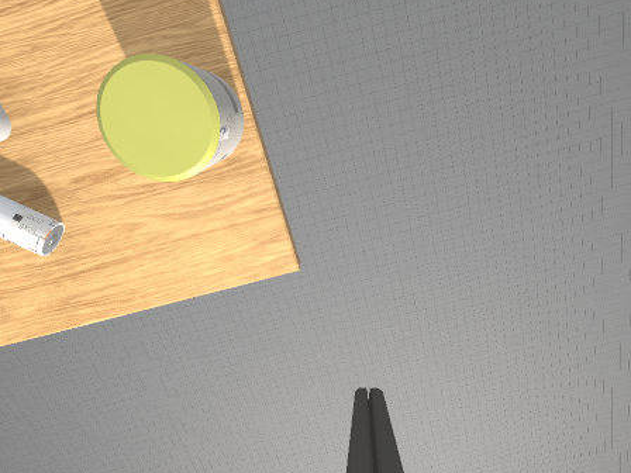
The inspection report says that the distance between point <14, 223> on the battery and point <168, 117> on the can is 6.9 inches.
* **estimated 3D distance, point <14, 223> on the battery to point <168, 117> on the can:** 6.9 inches
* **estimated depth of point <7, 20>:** 12.7 inches
